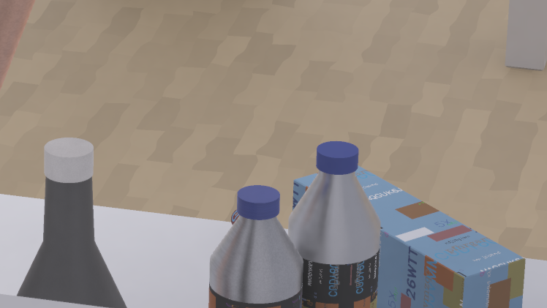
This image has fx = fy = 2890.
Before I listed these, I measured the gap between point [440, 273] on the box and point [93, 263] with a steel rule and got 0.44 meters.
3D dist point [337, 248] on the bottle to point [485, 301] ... 0.16 meters
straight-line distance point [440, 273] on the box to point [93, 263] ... 0.44 meters
